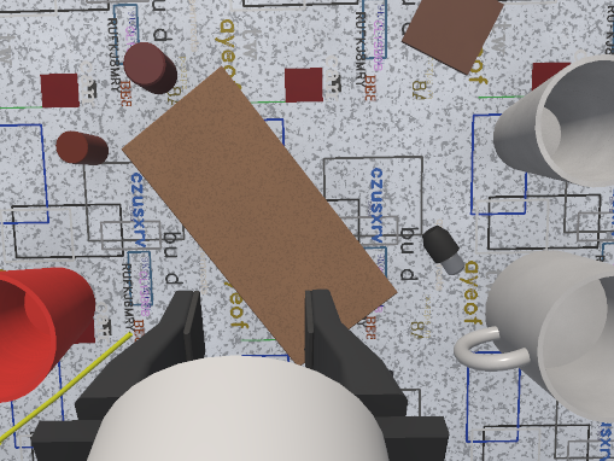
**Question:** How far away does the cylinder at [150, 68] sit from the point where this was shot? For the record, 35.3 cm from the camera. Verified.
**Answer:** The camera is 35.3 cm from the cylinder at [150, 68].

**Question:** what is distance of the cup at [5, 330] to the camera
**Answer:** The camera is 37.3 cm from the cup at [5, 330].

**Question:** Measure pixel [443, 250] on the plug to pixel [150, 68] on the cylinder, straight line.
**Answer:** 22.7 cm

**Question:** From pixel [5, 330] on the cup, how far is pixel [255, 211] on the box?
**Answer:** I get 19 cm.

